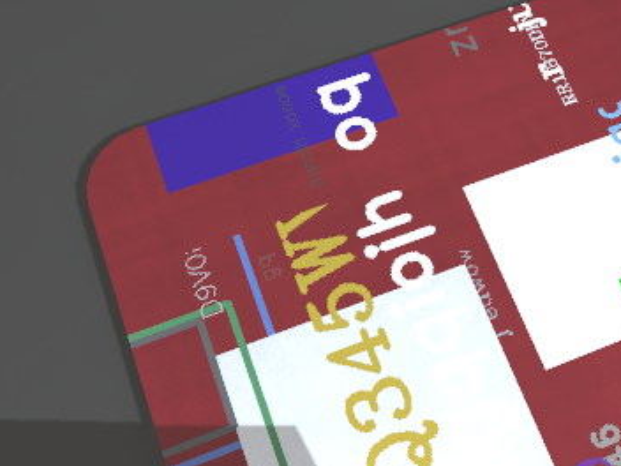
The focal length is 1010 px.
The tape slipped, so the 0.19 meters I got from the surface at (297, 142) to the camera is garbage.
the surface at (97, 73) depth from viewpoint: 0.235 meters.
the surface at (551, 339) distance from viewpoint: 0.196 meters.
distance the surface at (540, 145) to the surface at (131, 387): 0.097 meters.
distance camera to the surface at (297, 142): 0.22 meters.
